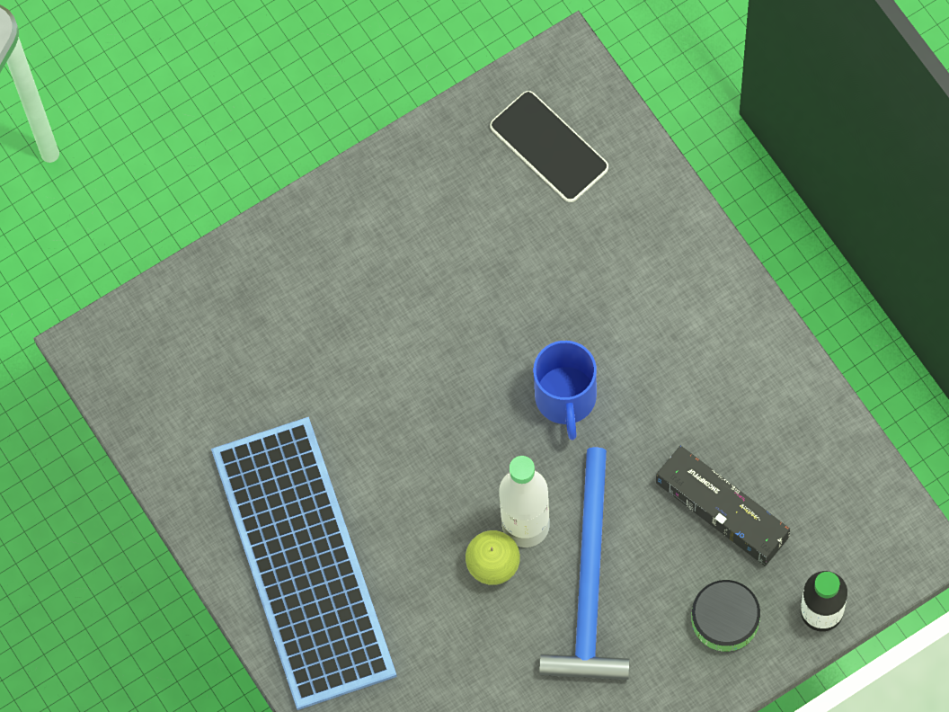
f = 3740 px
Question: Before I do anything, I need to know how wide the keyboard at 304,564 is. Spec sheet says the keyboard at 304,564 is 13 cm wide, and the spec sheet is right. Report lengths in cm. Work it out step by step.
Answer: Real size = 13.0 cm, as given
Answer: 13.0 cm
